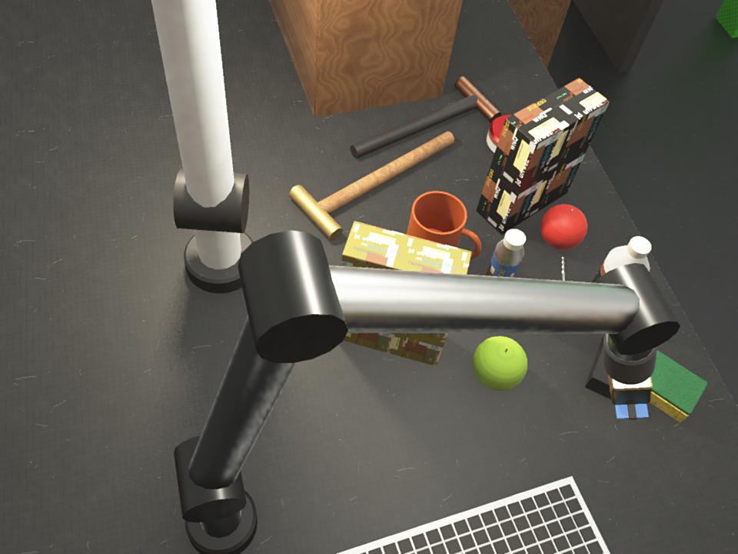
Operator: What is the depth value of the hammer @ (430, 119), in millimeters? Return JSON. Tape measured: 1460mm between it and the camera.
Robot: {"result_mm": 1460}
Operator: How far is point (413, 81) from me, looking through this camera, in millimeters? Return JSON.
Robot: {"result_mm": 1477}
